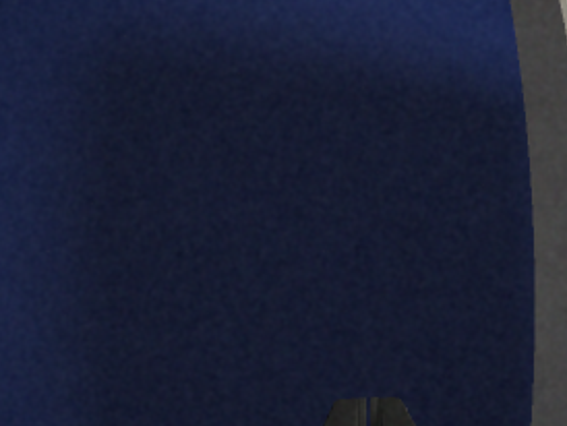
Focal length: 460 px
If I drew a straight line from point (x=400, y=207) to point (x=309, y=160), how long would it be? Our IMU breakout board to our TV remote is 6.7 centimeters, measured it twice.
approx. 18.8 centimeters
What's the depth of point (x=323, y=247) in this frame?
approx. 78.9 centimeters
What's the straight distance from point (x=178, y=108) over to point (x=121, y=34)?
approx. 18.9 centimeters
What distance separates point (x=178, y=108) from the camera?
approx. 77.6 centimeters
